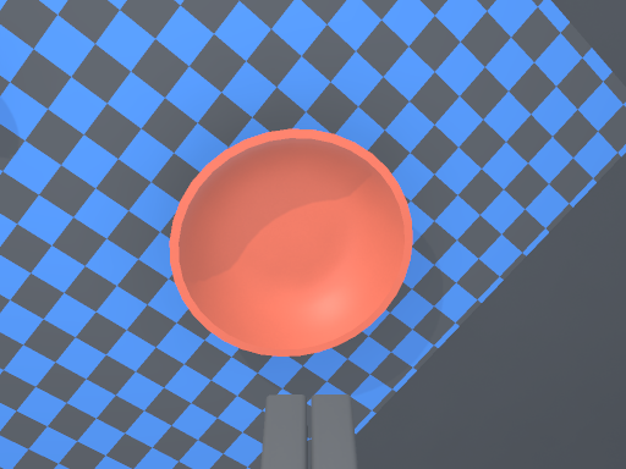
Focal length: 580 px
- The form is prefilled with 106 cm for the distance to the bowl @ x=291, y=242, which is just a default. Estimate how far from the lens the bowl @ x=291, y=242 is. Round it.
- 22 cm
